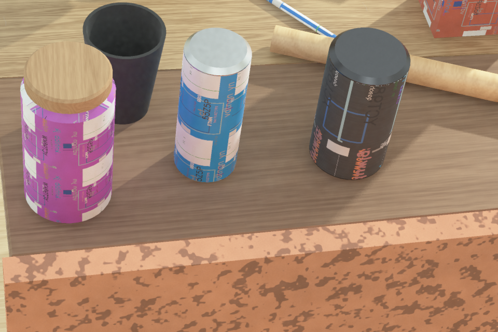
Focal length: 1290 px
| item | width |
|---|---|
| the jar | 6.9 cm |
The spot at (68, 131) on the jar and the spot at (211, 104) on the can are 12 cm apart.
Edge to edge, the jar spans 6.9 cm.
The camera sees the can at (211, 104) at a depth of 100.3 cm.
